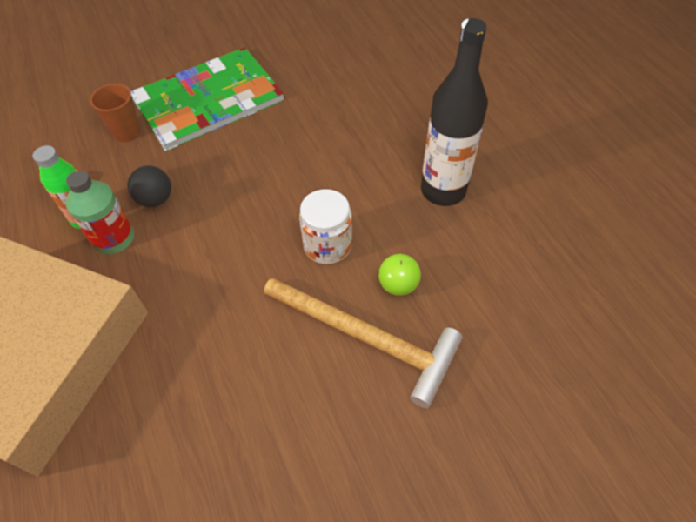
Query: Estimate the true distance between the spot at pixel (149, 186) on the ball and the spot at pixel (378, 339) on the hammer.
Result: 427 mm
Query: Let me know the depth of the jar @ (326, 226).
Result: 788 mm
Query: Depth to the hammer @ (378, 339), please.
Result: 770 mm
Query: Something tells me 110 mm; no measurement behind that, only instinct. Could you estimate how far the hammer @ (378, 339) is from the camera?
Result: 770 mm
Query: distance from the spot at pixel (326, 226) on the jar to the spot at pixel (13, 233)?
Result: 516 mm
